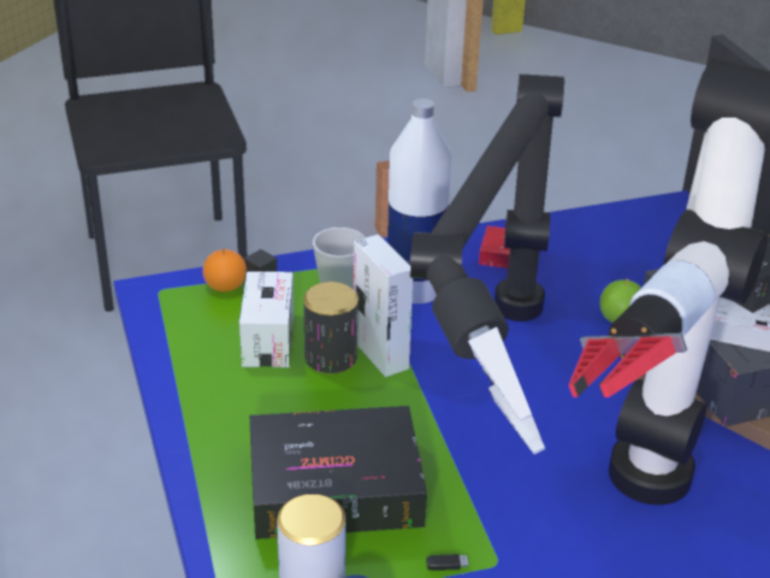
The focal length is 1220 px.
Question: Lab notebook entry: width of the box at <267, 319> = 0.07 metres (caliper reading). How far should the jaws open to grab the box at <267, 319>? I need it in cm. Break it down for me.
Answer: True size ≈ 7.0 cm (given)
No estimate is needed, so the answer is 7.0 cm.
